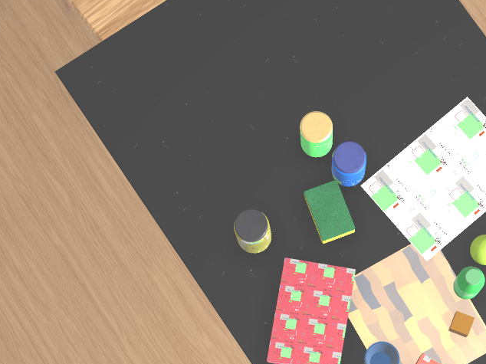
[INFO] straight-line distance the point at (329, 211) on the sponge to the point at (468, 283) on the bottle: 0.3 meters
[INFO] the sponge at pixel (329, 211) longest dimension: 0.1 meters
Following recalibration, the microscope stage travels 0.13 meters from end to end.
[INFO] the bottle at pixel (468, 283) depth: 2.5 meters
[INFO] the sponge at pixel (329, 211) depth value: 2.6 meters
